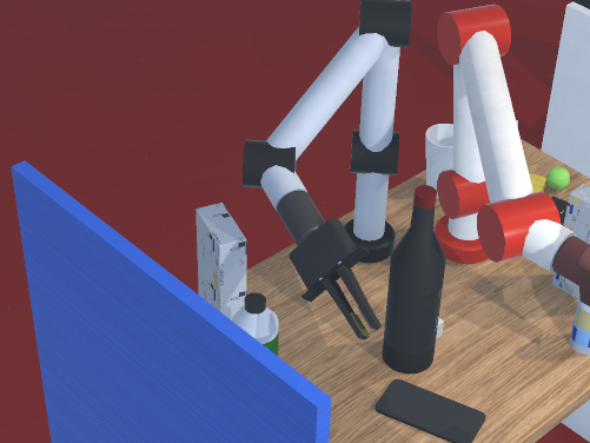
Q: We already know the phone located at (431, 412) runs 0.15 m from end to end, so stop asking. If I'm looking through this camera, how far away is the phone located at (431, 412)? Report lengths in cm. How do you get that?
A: True size = 15.0 cm (as stated)
Edges: (382, 393), (477, 431)
Size in pixels = √((477 - 382)² + (431 - 393)²) = 102 px
Focal length ≈ 1300 px
Distance from the camera = focal length × true size / size in pixels = 1300 × 15.0 / 102 = 191.2 cm
